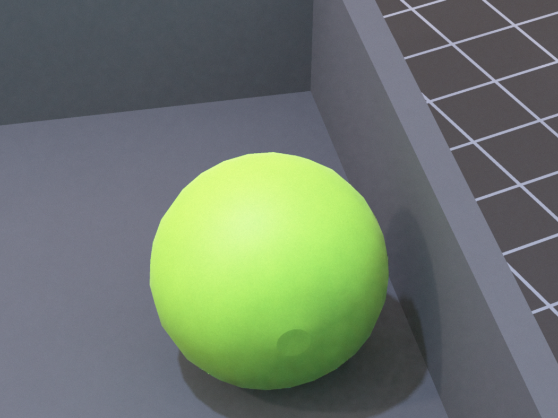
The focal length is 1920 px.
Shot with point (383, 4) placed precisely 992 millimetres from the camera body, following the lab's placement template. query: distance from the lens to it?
992 millimetres
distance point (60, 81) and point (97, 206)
approx. 74 millimetres
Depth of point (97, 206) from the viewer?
approx. 846 millimetres
